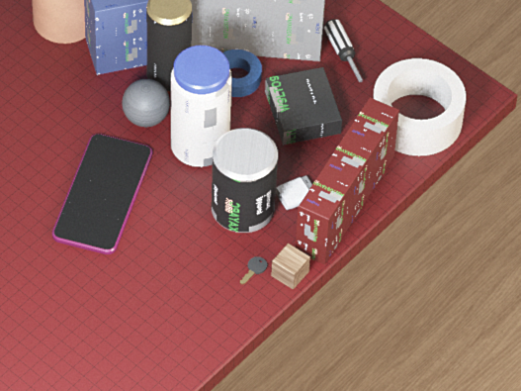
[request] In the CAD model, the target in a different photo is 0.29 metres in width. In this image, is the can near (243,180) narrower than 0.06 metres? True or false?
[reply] False.
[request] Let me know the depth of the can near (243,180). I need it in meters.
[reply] Around 3.16 metres.
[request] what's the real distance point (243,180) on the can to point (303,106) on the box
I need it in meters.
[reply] Around 0.2 metres.
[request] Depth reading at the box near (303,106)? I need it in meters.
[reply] Around 3.32 metres.
